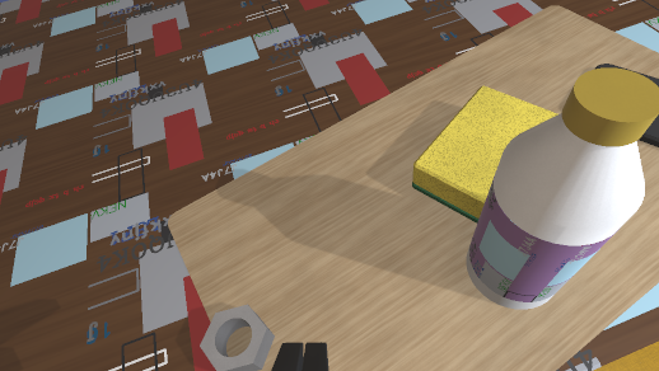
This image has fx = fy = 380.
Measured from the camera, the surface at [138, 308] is 29.1 centimetres away.
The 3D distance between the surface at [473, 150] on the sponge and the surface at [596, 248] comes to 12.8 centimetres.
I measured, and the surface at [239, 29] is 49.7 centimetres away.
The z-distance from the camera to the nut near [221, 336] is 25.7 centimetres.
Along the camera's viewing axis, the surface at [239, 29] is 49.7 centimetres out.
